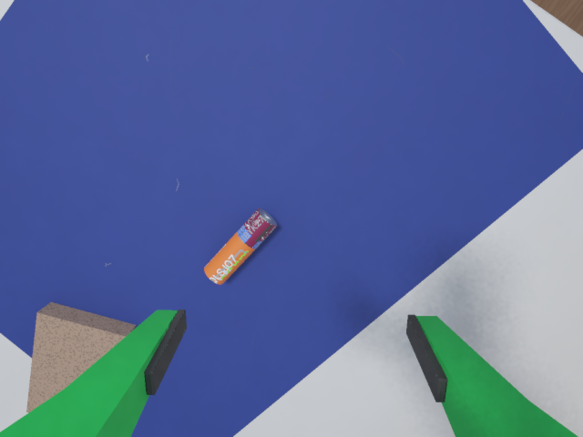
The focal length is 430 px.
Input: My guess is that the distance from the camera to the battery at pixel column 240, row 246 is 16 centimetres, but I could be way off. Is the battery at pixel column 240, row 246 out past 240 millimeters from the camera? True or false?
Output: True.
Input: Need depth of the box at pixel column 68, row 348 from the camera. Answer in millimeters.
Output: About 380 millimeters.
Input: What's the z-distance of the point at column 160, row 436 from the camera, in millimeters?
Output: About 427 millimeters.
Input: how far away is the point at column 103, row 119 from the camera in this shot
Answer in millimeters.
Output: About 345 millimeters.
